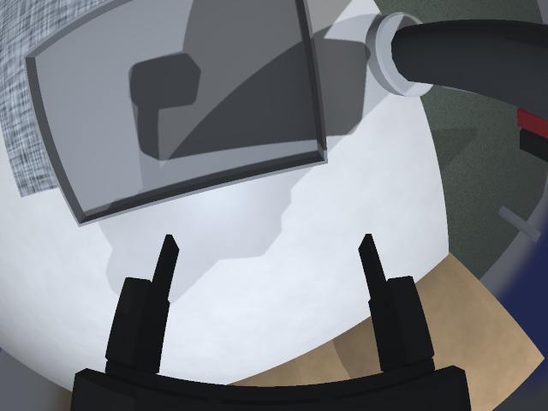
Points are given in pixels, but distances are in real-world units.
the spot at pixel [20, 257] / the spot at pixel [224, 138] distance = 364 millimeters
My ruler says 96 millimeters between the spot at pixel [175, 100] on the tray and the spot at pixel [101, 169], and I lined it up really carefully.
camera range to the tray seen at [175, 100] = 161 millimeters
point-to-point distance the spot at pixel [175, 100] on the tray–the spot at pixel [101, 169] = 96 millimeters
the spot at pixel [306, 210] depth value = 242 millimeters
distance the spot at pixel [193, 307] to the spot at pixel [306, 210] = 204 millimeters
